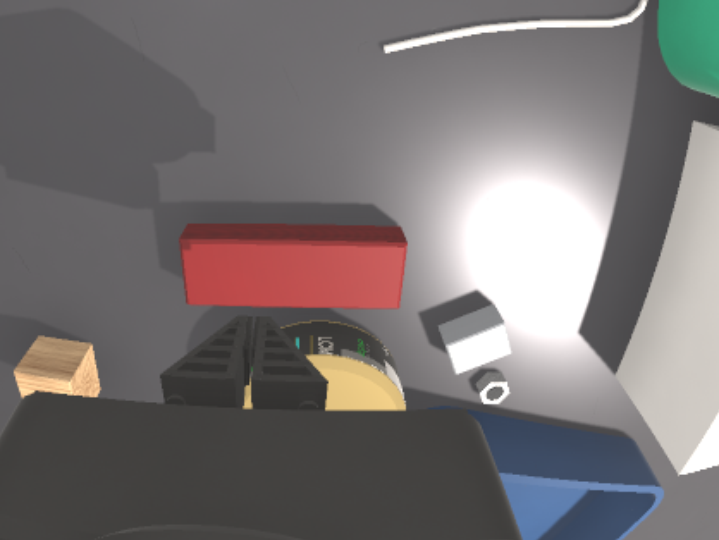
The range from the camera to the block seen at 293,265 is 199 mm.
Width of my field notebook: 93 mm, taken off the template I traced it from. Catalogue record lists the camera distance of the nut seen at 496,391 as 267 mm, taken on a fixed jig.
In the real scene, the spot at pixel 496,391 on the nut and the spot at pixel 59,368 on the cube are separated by 235 mm, point to point.
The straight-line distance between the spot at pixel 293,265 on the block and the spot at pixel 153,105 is 89 mm.
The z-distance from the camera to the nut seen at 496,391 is 267 mm.
